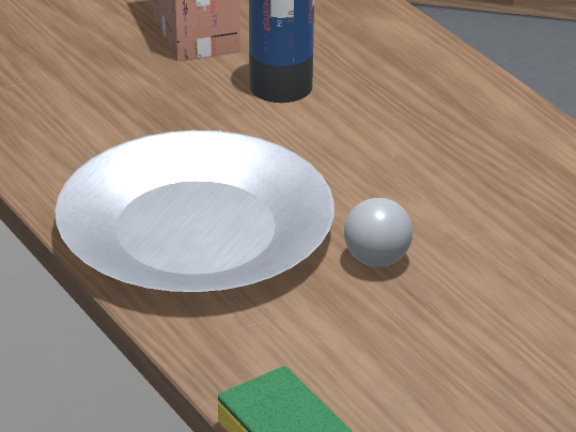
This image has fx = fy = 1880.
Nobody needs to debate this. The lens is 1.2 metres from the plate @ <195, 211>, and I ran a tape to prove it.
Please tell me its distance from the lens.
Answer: 1.2 metres
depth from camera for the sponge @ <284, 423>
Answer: around 1 metre
